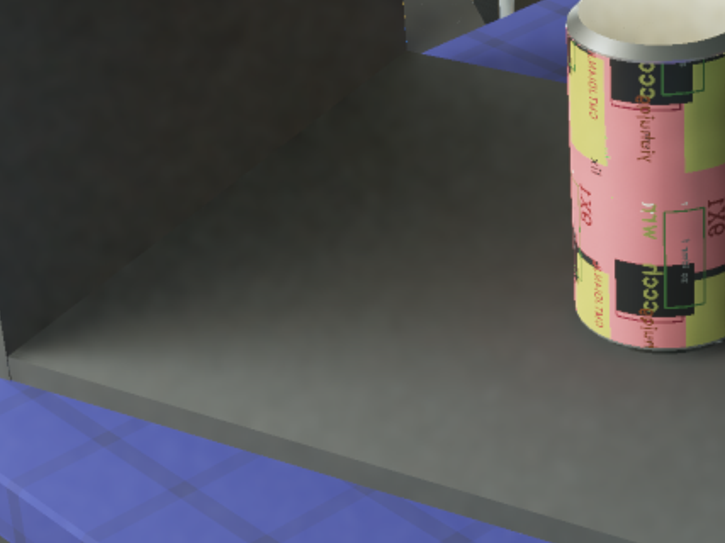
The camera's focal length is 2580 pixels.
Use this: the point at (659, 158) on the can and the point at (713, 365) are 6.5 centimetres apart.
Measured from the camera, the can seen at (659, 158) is 68.3 centimetres away.
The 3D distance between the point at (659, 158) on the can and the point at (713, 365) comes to 6.5 centimetres.
